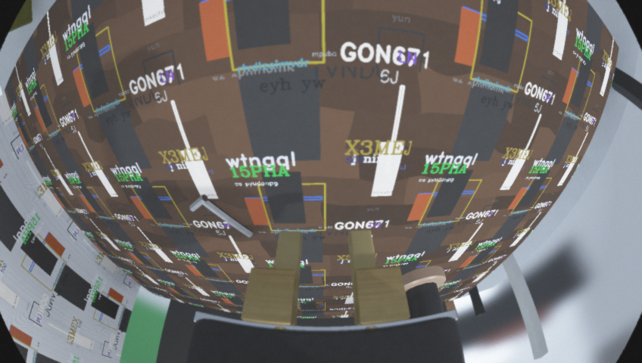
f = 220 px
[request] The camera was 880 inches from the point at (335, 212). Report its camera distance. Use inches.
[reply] That 880 inches doesn't fit this picture. I'd estimate 7.4 inches.
